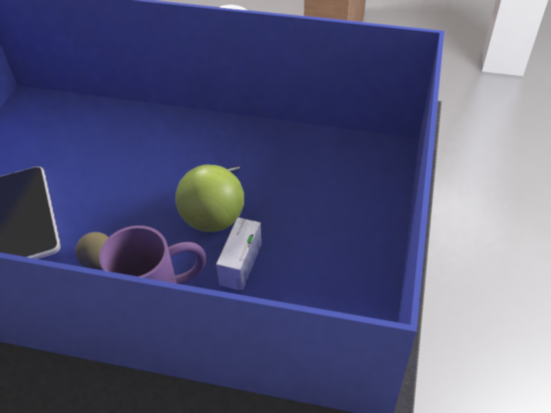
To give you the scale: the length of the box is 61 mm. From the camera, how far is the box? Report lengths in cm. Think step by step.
Real size ≈ 6.1 cm (given)
Edge pixels: (225, 286), (252, 221)
Size in pixels = √((252 − 225)² + (286 − 221)²) = 70 px
Focal length ≈ 660 px
Depth = focal length × real size ÷ size in pixels = 660 × 6.1 ÷ 70 = 57.5 cm
